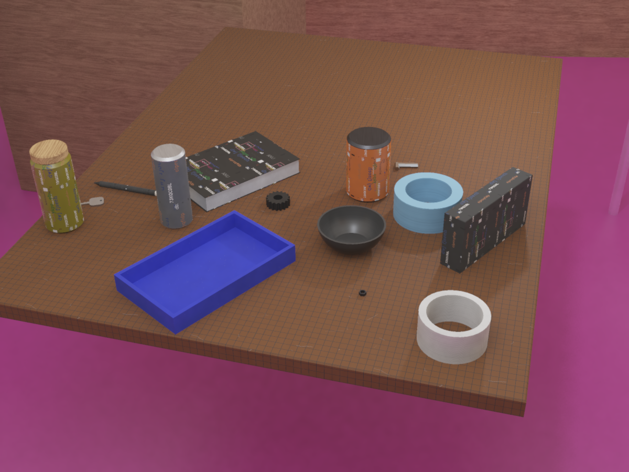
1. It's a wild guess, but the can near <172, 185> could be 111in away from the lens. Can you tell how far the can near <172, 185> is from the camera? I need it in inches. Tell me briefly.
53in or so.
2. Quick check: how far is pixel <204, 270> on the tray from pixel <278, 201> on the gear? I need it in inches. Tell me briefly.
About 8in.
